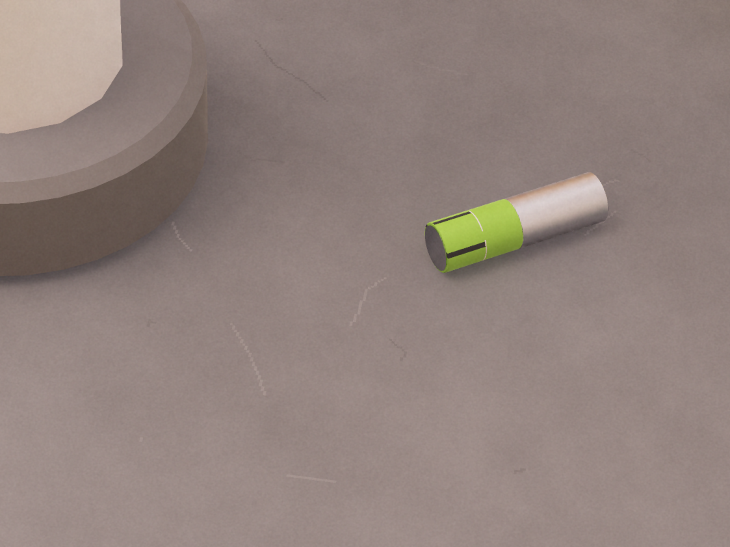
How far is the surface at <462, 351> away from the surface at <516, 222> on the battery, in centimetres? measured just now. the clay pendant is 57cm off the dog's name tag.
The surface at <516, 222> on the battery and the surface at <462, 351> are 4.1cm apart.
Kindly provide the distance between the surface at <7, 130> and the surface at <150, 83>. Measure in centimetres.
The segment joining the surface at <7, 130> and the surface at <150, 83> has a length of 4.2cm.
